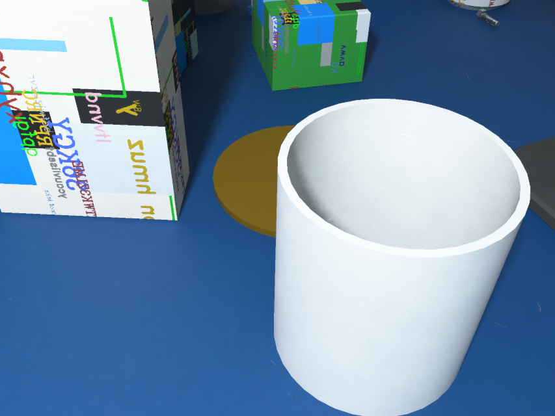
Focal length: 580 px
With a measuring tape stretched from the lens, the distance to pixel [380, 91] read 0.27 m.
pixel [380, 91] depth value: 0.27 m.
